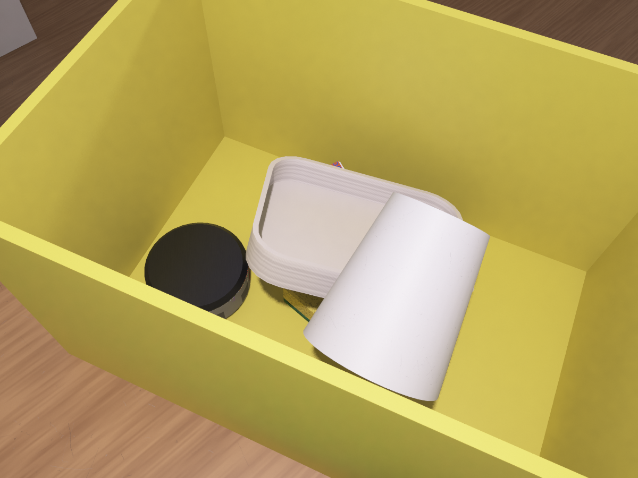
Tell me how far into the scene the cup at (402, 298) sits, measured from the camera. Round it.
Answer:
34 cm
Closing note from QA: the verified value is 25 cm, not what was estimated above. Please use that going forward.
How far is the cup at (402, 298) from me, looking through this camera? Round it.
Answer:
25 cm
